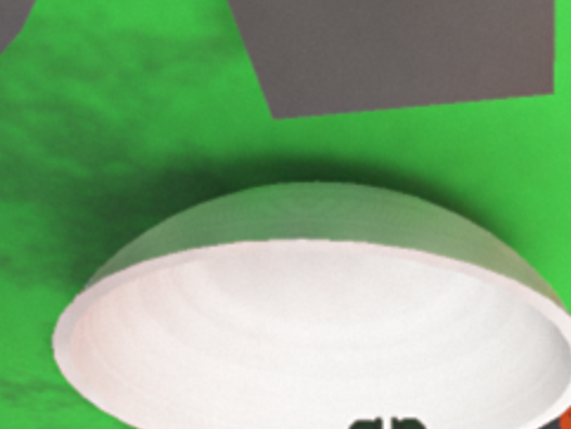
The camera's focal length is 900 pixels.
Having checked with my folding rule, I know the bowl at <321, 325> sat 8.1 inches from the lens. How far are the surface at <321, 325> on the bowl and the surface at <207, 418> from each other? I get 1.3 inches.
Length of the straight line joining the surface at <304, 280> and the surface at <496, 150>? 2.1 inches
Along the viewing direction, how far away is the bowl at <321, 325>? It's 8.1 inches, as stated.
